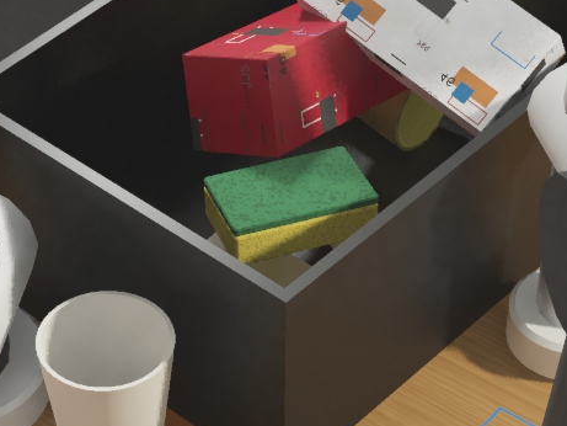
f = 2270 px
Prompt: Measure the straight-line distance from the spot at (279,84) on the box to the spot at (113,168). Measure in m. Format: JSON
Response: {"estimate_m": 0.22}

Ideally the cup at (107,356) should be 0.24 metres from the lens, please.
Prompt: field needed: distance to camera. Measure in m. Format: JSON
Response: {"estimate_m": 1.49}

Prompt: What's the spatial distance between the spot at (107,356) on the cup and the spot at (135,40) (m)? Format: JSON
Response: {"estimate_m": 0.27}

